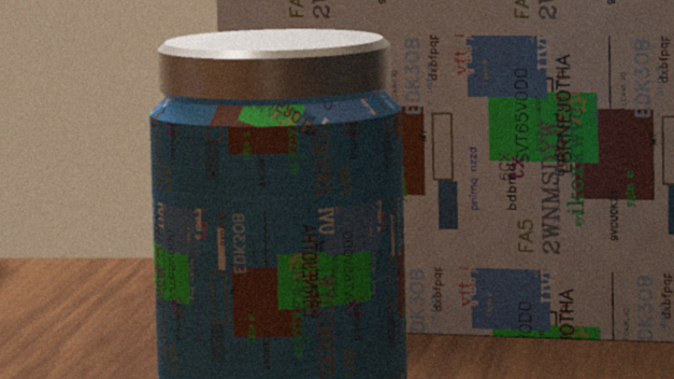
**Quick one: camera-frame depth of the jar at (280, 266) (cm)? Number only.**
86.3

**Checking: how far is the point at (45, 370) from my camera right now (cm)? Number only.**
108

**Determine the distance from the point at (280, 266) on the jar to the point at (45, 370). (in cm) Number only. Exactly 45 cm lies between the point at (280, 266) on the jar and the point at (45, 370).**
45

